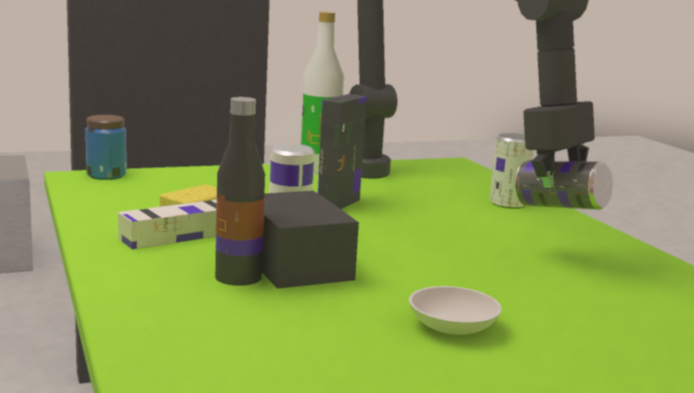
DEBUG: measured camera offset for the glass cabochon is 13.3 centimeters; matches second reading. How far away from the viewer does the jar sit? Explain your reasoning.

True size ~ 6.6 cm
Endpoints: (86, 147), (125, 147)
Apparent size = 125 - 86 = 39 px
Focal length ~ 880 px
Distance = focal length * true size / apparent size = 880 * 6.6 / 39 = 148.9 cm
